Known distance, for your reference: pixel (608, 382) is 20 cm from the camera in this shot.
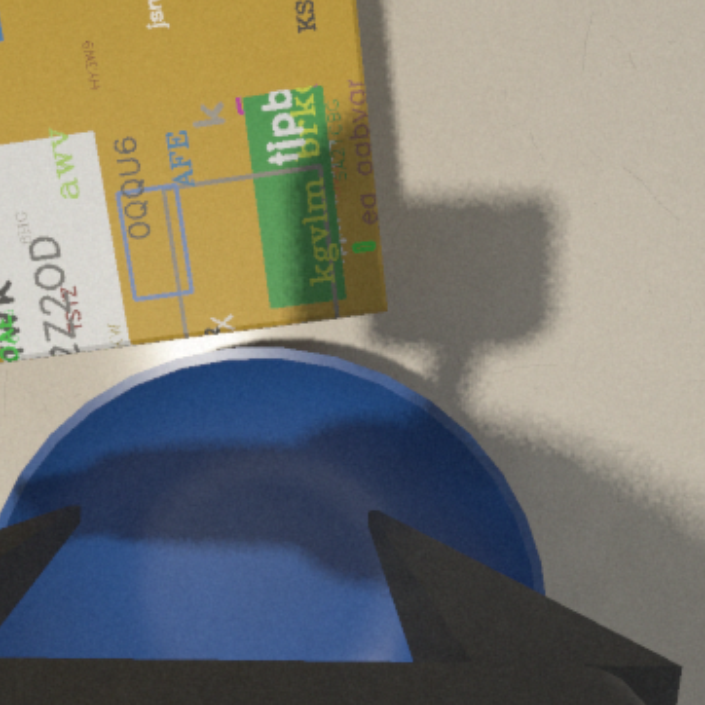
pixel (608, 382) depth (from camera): 20 cm
